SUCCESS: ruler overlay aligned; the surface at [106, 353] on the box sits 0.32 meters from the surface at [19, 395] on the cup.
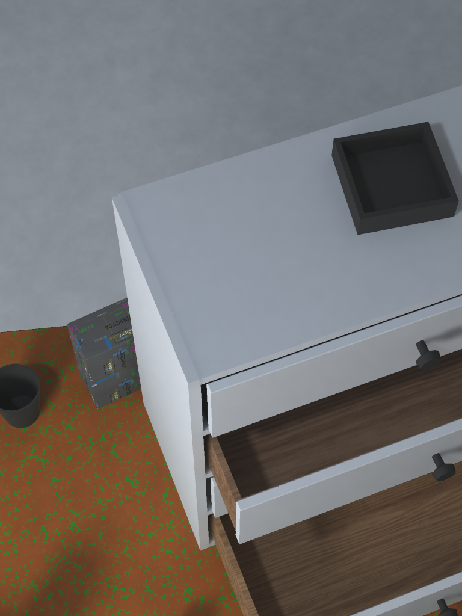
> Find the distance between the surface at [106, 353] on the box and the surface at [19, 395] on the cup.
0.32 meters, as you mentioned.
